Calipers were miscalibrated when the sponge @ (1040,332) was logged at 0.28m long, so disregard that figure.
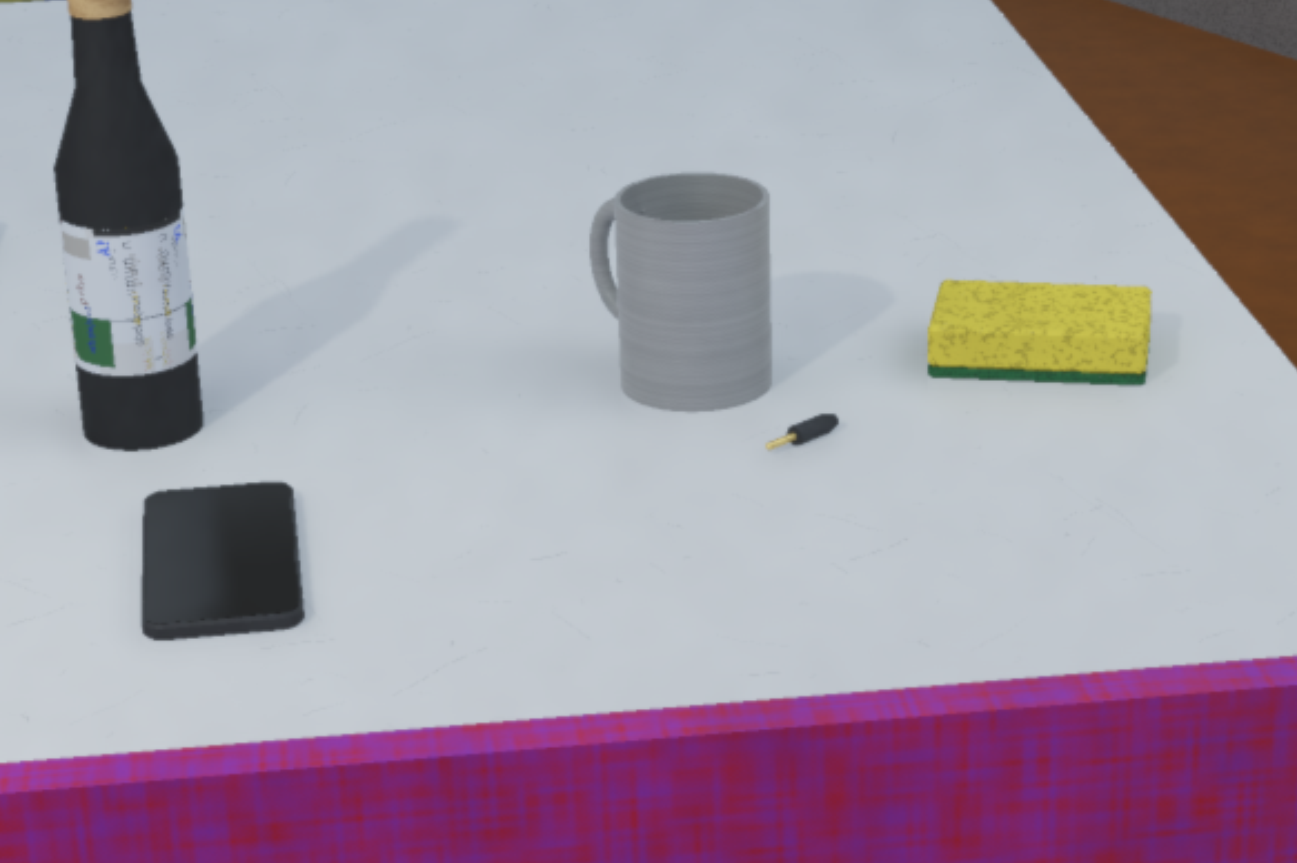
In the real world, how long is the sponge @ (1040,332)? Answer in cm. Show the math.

Depth ≈ 156.6 cm
Endpoints: (928, 327), (1148, 336)
Span in the image = √((1148 − 928)² + (336 − 327)²) = 220 px
Focal length ≈ 3140 px
Physical span = depth × span in the image / focal length = 156.6 × 220 / 3140 = 11.0 cm
